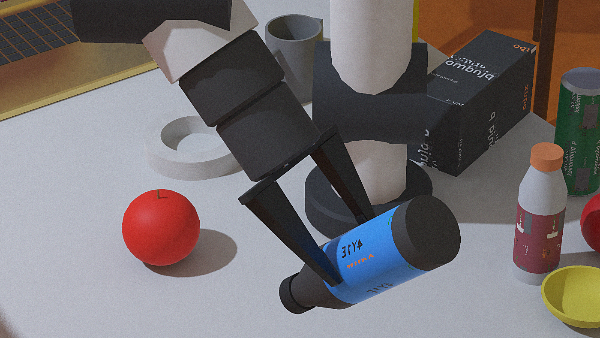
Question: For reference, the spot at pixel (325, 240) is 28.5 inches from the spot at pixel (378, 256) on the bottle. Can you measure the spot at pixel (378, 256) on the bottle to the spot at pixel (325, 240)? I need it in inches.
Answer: 28.5 inches

